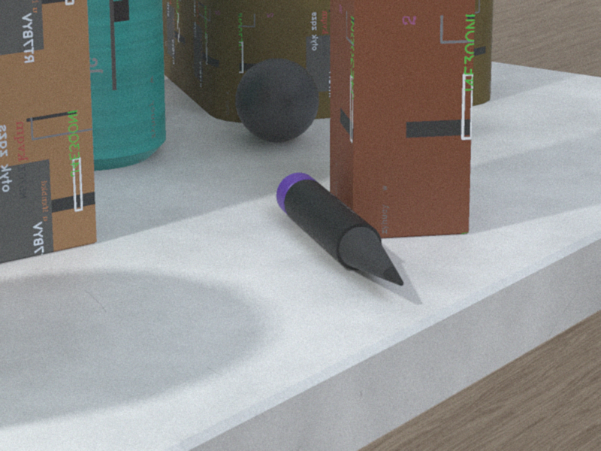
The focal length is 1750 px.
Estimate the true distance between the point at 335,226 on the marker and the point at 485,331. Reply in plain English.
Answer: approx 0.058 m
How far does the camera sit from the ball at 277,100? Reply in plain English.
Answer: About 0.681 m from the camera.
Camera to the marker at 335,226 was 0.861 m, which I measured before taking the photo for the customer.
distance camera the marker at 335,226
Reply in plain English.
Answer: No need to estimate: it's 0.861 m.
